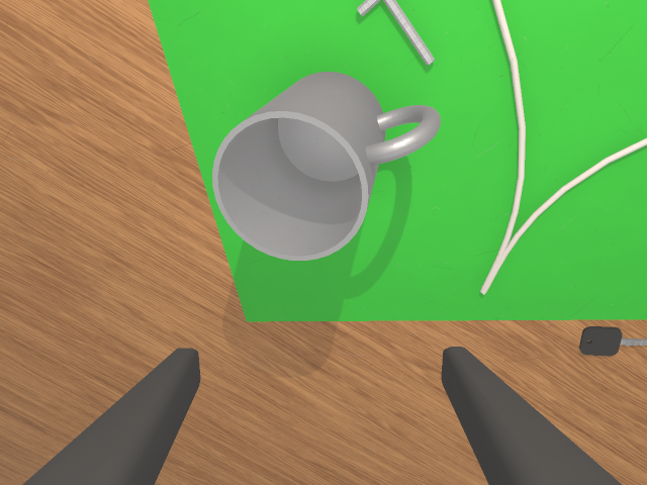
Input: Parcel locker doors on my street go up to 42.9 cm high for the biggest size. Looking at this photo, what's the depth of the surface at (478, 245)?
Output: 33.5 cm
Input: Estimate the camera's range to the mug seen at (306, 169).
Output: 32.7 cm
